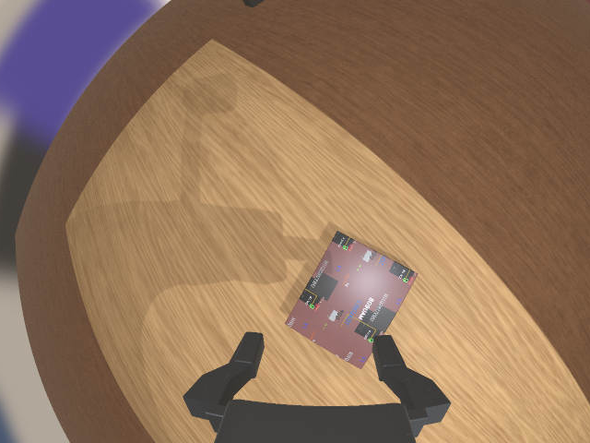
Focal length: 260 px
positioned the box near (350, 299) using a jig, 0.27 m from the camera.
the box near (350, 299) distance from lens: 0.27 m
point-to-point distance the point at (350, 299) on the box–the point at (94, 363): 2.497 m
